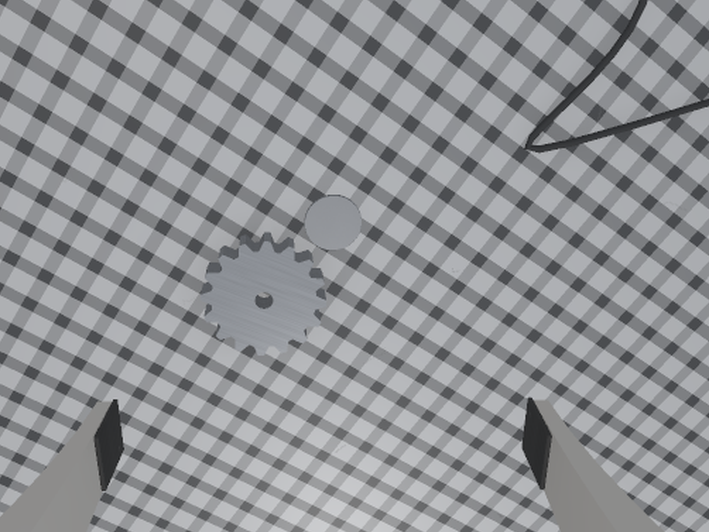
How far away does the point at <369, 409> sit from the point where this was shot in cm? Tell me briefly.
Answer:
It's roughly 33.1 cm from the lens.
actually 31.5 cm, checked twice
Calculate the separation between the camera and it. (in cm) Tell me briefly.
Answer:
Based on your figure, 31.5 cm.
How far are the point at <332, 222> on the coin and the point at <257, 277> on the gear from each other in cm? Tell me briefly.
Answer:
3.7 cm
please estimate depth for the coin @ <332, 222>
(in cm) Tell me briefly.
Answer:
Depth: 27.8 cm.
